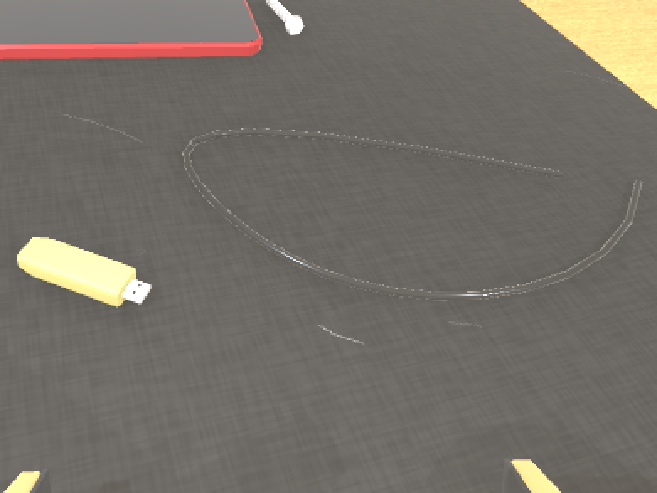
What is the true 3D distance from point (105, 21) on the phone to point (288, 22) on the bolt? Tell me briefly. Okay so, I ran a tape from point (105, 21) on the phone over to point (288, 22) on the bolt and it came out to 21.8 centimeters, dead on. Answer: It's 21.8 centimeters, as stated.
